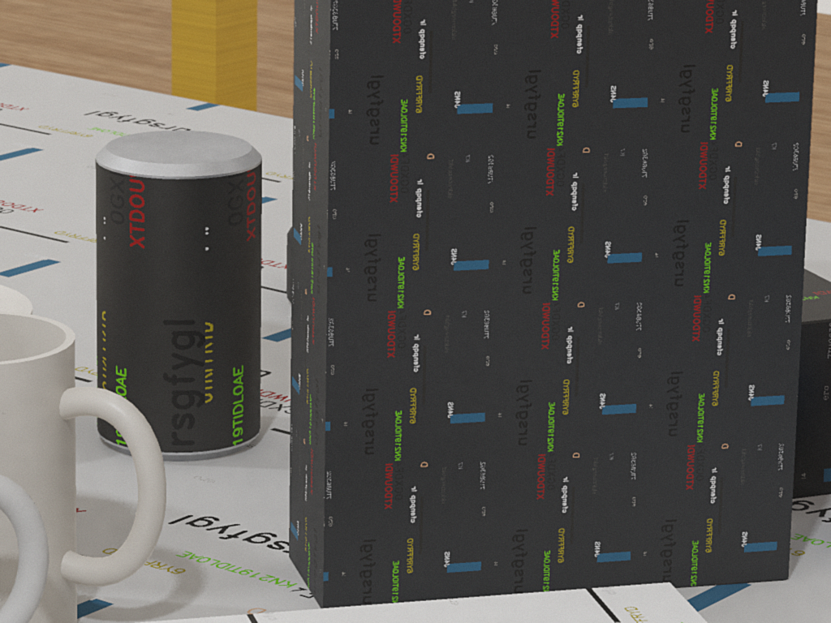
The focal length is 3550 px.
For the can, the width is 0.07 metres.
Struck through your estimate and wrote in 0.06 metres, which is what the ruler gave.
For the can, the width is 0.06 metres.
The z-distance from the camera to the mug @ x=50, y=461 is 1.11 metres.
